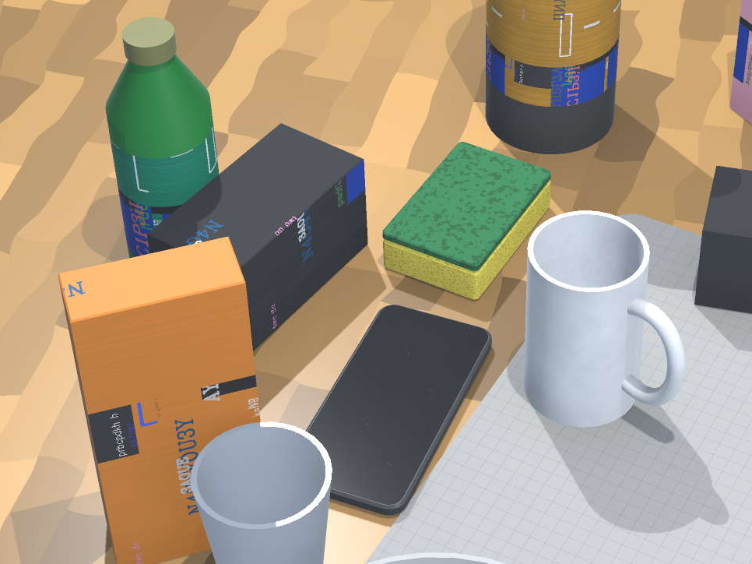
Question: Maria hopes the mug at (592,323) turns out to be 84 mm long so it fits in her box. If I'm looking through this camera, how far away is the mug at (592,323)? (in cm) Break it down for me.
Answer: Actual size ≈ 12.1 cm
Edge pixels: (604, 213), (604, 424)
Apparent size = 424 - 213 = 211 px
Focal length ≈ 1860 px
Depth = focal length × actual size / apparent size = 1860 × 12.1 / 211 = 106.7 cm
